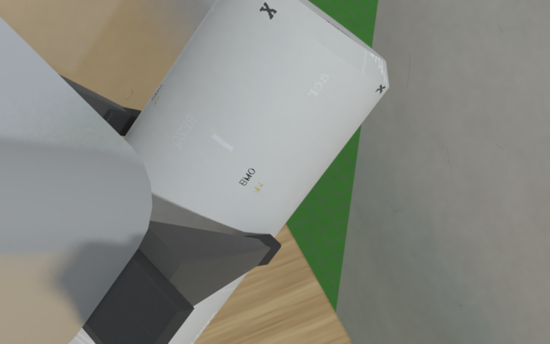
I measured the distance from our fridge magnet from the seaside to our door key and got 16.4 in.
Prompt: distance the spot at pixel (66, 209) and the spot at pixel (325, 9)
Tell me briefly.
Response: approx 71 in

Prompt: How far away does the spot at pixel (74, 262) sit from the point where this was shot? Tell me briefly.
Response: It's roughly 5.6 in from the lens.

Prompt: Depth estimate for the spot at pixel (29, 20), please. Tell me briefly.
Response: About 15.7 in from the camera.

